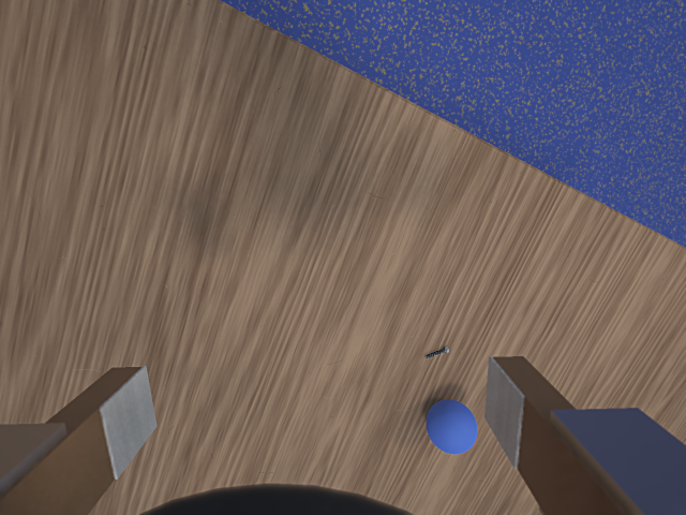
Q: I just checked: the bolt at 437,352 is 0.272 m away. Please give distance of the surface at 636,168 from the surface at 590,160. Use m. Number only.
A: 0.199
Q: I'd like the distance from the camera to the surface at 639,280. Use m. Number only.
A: 0.319
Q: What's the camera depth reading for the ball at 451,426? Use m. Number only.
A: 0.261
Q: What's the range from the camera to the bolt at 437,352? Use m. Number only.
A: 0.272
